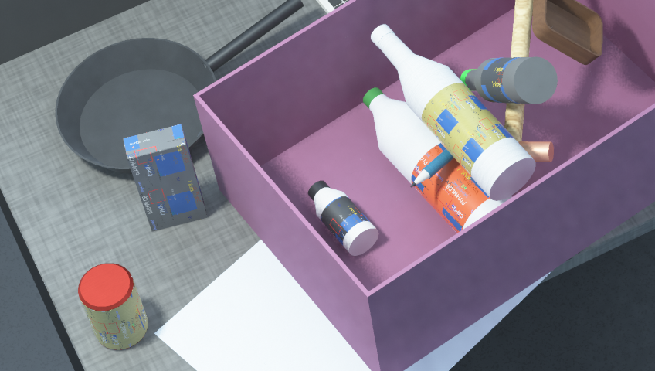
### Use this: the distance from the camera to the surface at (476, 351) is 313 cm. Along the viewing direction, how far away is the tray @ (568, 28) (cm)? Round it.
229 cm

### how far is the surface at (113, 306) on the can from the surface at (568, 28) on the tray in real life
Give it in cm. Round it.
66 cm

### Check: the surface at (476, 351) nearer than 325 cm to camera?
yes

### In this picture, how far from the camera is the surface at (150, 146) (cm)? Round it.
222 cm

